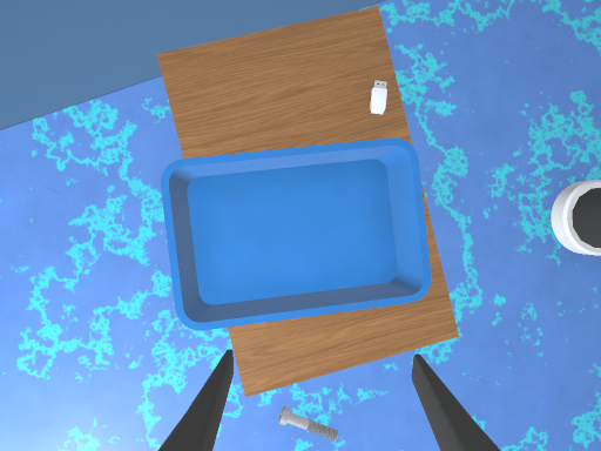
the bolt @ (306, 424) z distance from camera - 44.4 cm
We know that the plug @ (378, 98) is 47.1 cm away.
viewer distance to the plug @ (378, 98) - 47.1 cm
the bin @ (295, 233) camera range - 47 cm
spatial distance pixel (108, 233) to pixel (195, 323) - 17 cm
